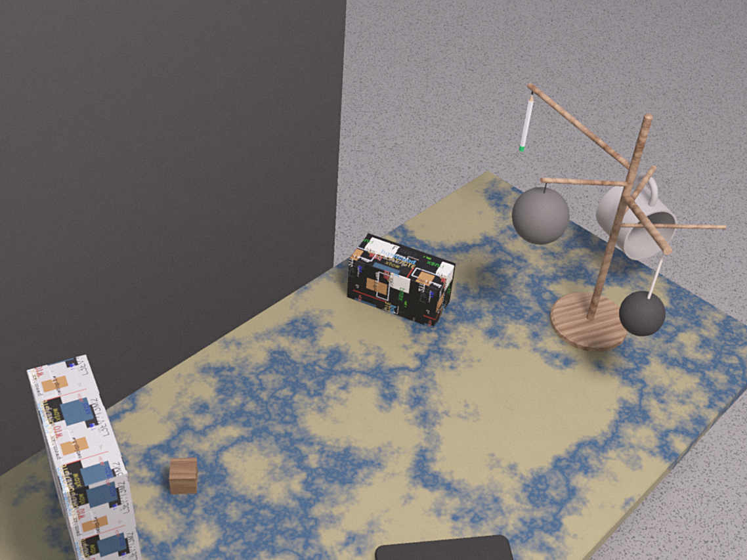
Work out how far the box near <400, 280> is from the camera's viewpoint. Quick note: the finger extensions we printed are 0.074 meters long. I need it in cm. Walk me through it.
Real size ≈ 9.6 cm
Edge pixels: (388, 311), (410, 248)
Apparent size = √((410 − 388)² + (311 − 248)²) = 67 px
Focal length ≈ 1030 px
Depth = focal length × real size / apparent size = 1030 × 9.6 / 67 = 147.6 cm
